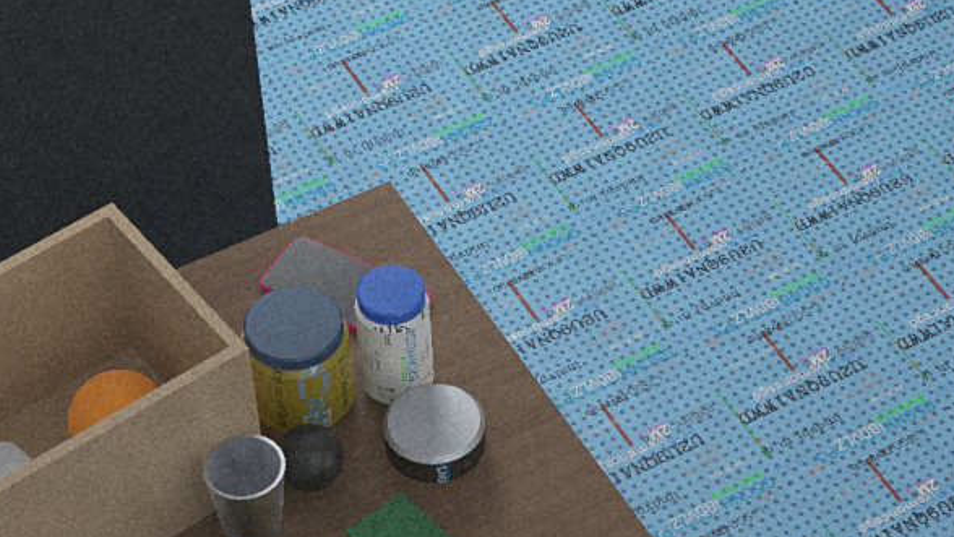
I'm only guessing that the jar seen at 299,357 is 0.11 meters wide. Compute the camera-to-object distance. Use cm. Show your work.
Real size ≈ 8.1 cm
Edge pixels: (252, 364), (350, 350)
Apparent size = √((350 − 252)² + (364 − 350)²) = 99 px
Focal length ≈ 2840 px
Depth = focal length × real size / apparent size = 2840 × 8.1 / 99 = 232.4 cm
